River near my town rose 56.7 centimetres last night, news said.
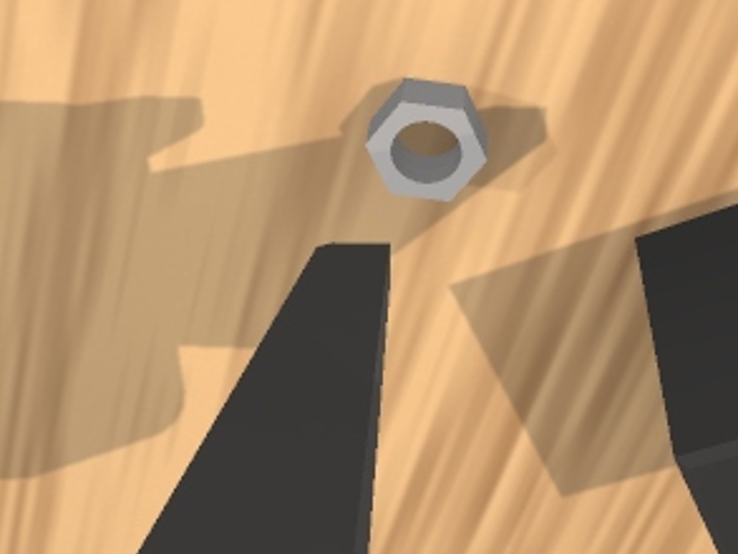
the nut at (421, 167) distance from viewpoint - 14.2 centimetres
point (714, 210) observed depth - 14.5 centimetres
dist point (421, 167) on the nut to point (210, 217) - 3 centimetres
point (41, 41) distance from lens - 14.1 centimetres
